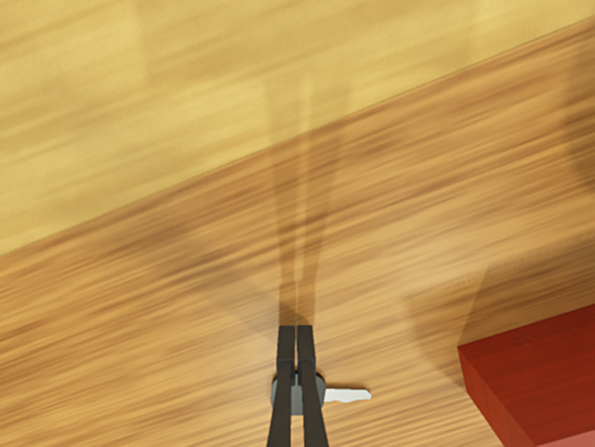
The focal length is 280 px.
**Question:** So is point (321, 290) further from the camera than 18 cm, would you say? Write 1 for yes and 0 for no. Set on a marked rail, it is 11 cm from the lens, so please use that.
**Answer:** 0

